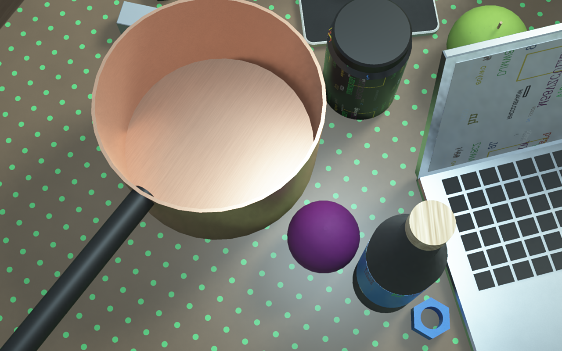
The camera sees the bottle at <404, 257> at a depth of 514 mm.
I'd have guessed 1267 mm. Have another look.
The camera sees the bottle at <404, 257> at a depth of 514 mm.
